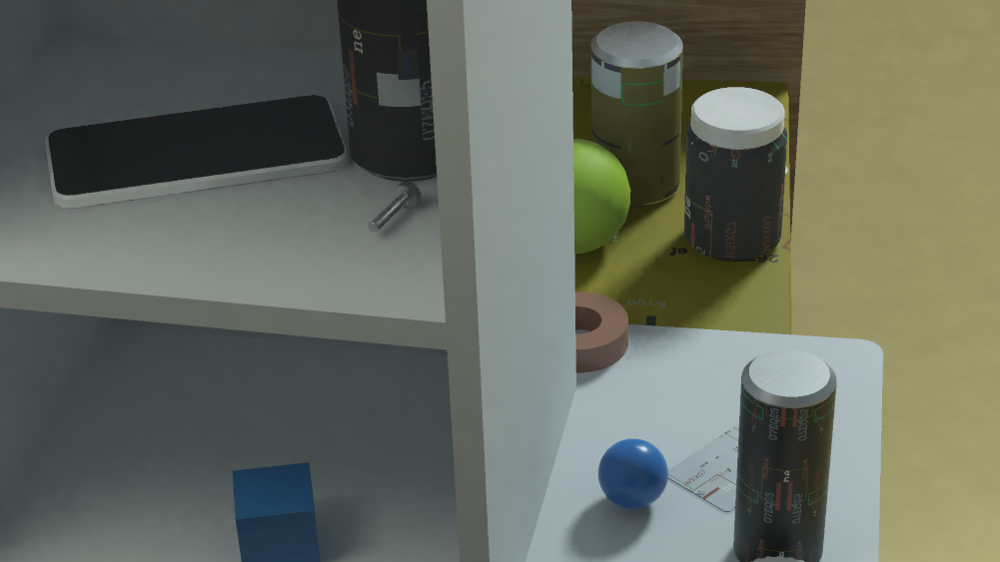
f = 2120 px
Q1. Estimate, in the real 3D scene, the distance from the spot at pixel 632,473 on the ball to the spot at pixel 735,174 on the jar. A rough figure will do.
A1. 29 cm

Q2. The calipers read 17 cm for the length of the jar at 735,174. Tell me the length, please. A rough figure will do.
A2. 17 cm

